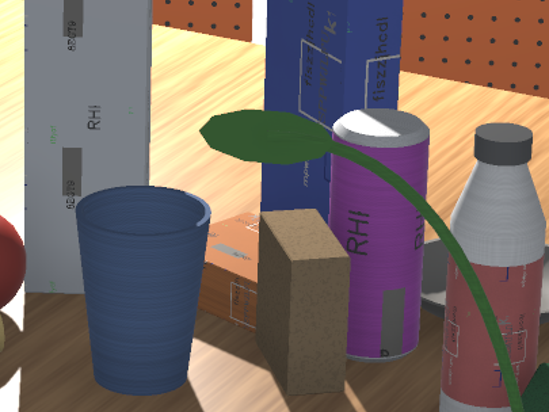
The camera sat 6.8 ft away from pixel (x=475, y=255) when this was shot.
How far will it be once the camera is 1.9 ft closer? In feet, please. 4.9 ft
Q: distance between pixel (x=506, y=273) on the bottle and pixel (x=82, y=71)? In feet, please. around 1.3 ft
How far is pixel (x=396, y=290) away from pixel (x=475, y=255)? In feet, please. around 0.5 ft
